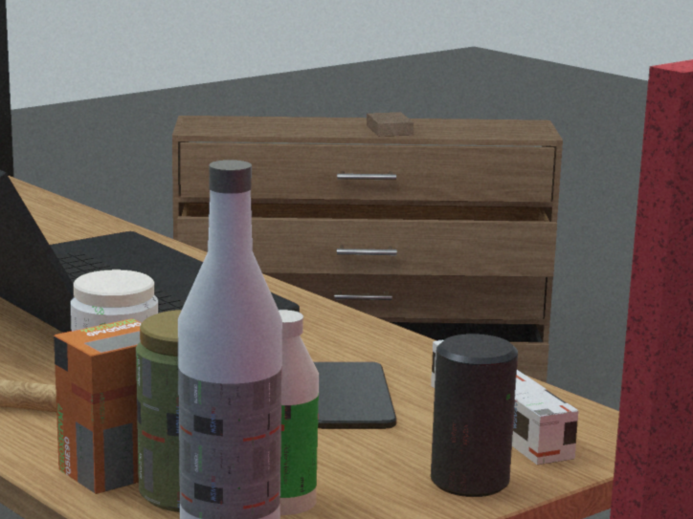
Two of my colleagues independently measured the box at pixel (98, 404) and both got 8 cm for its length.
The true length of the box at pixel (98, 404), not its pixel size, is 8 cm.
